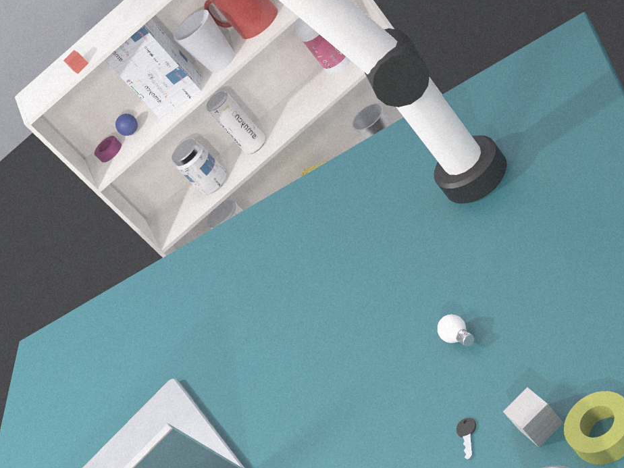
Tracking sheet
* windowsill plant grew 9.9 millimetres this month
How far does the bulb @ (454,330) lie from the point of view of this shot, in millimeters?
1158
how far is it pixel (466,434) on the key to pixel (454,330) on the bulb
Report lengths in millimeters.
118
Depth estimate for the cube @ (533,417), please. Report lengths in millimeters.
1013
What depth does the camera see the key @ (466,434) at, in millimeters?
1085
